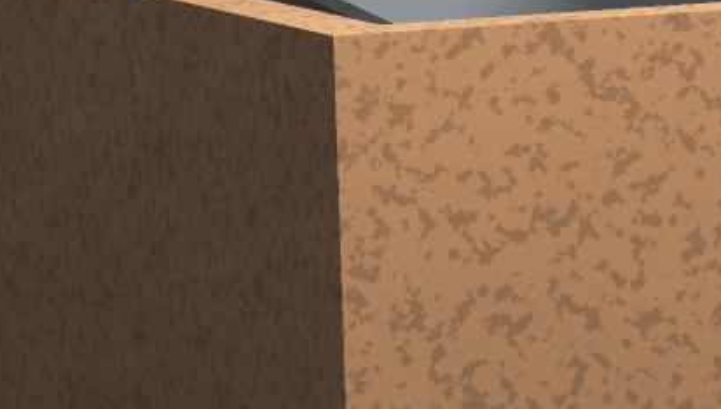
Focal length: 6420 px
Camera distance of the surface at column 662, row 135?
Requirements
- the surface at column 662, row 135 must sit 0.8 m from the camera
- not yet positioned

Close to 0.943 m.

